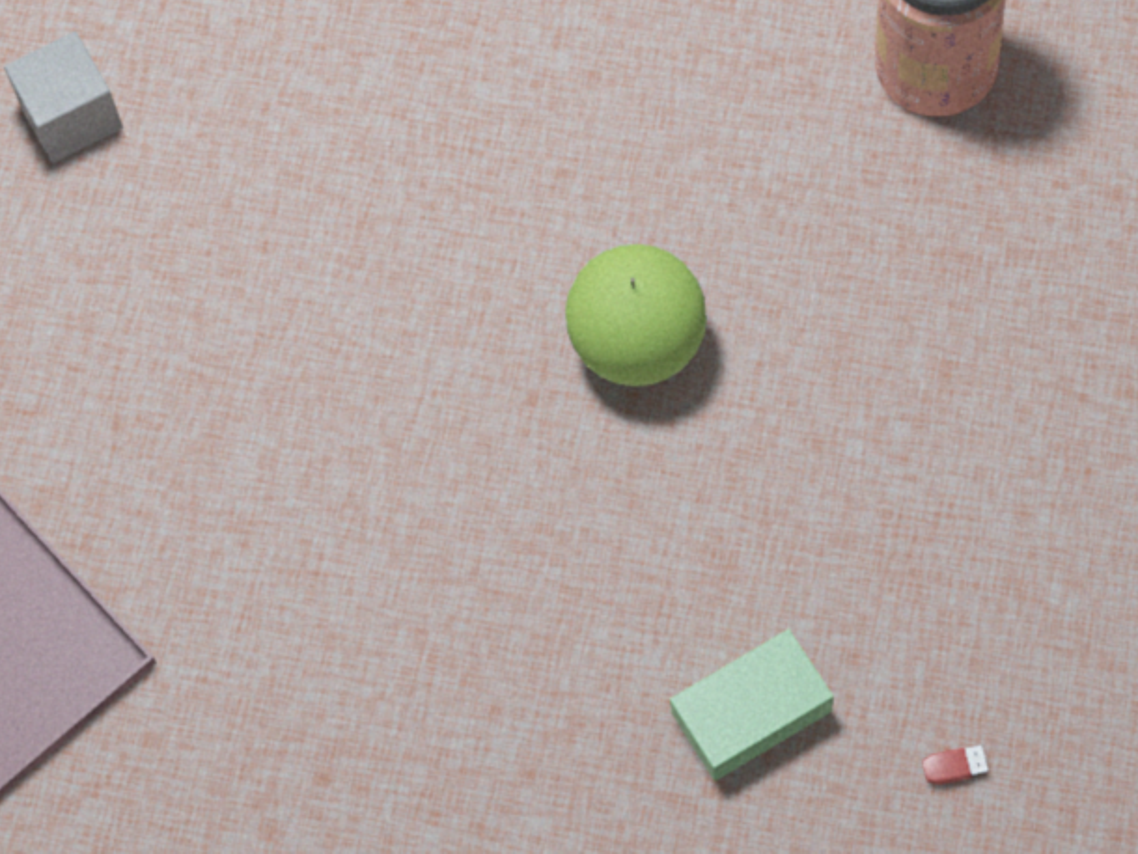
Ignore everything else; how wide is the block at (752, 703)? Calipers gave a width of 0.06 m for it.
0.06 m

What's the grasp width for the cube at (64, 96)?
Approx. 0.06 m

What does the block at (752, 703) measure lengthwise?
Approx. 0.09 m

